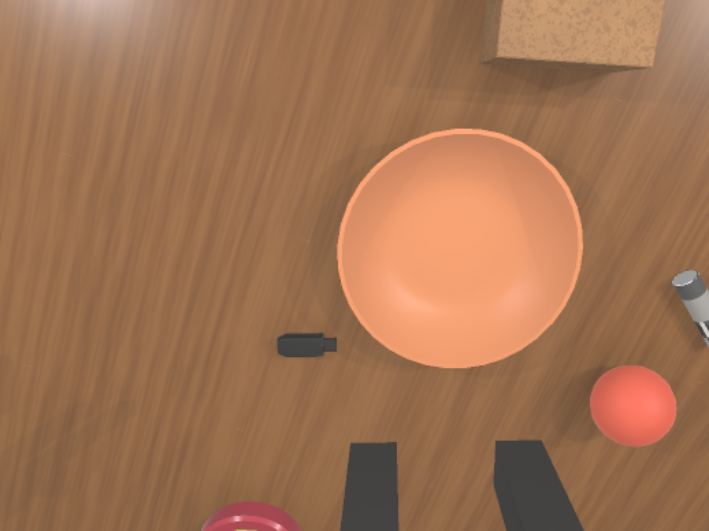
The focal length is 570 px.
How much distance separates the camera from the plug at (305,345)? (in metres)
0.419
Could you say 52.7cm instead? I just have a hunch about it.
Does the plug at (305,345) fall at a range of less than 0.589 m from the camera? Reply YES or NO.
YES
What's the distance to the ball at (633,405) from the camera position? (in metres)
0.375
